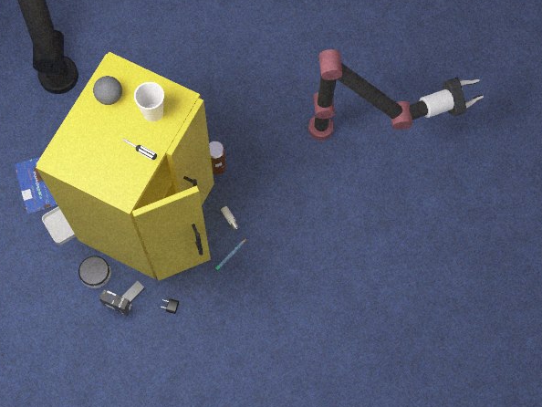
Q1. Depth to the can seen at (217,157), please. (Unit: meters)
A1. 2.66 meters

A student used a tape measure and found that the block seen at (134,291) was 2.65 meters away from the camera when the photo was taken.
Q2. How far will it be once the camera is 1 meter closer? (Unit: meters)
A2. 1.65 meters

